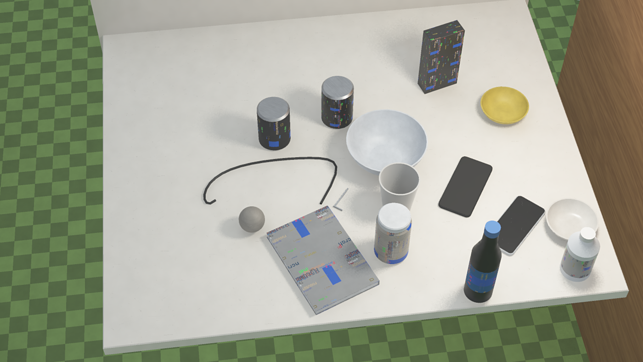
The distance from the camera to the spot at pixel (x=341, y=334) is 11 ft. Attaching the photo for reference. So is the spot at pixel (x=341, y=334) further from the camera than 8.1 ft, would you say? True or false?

true

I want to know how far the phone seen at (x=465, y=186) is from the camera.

8.4 ft

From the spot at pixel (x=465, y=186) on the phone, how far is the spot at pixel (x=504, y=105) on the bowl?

1 ft

